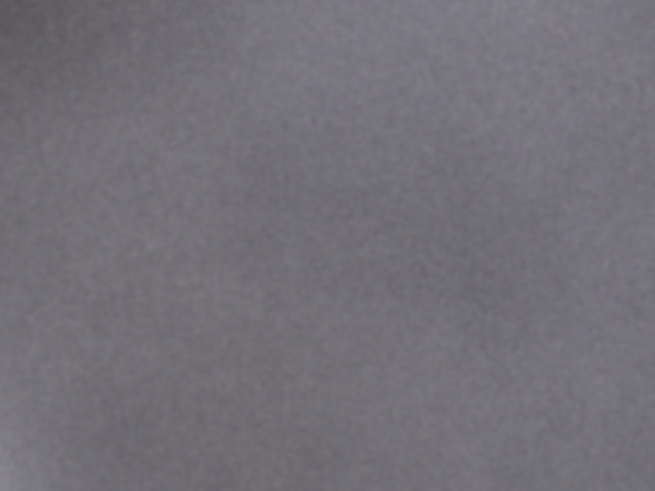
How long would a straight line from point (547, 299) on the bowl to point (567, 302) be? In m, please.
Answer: 0.002 m.
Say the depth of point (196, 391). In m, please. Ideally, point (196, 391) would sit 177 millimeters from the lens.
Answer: 0.181 m.
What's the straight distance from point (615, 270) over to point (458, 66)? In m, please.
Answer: 0.031 m.
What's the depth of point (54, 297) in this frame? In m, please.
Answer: 0.171 m.
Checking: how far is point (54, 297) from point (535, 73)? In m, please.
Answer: 0.059 m.
